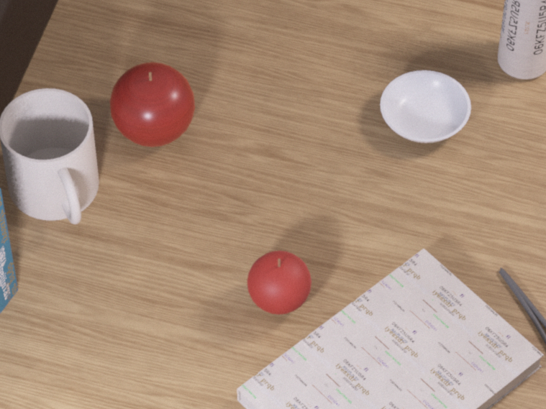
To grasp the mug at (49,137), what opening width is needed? 0.3 ft
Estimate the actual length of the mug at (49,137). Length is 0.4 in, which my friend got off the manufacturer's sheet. Roughly 0.4 ft. The 0.4 in figure must have the wrong number or unit.
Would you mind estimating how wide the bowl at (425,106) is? 0.3 ft
